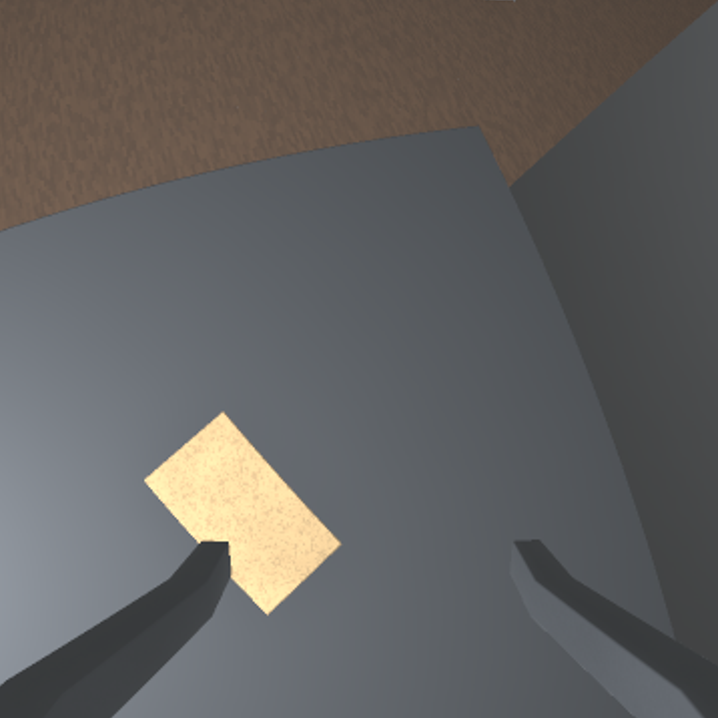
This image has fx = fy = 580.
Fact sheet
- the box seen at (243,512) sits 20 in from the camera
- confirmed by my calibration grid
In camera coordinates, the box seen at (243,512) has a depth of 20 in.
